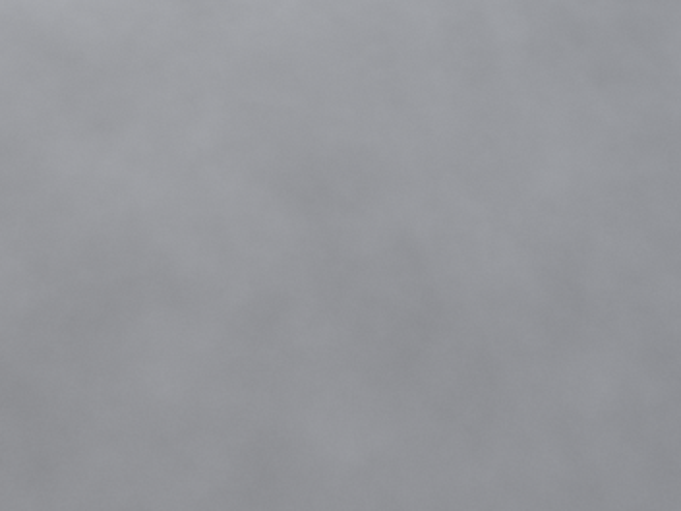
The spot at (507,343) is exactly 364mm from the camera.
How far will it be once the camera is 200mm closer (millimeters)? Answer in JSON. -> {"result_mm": 164}
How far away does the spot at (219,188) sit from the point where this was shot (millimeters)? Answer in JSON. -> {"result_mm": 381}
